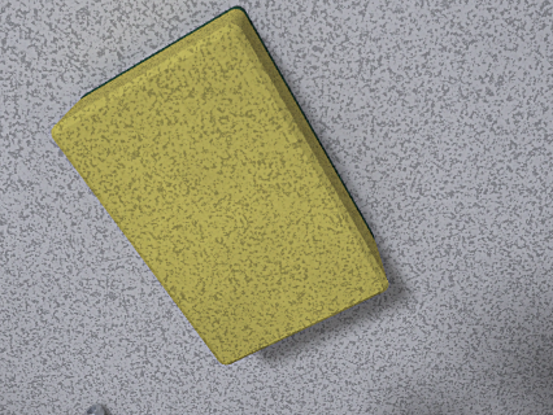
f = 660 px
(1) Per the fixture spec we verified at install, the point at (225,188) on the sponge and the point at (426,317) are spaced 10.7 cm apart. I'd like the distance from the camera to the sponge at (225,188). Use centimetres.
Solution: 19.3 cm.
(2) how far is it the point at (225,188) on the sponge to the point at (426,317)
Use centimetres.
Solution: 10.7 cm.
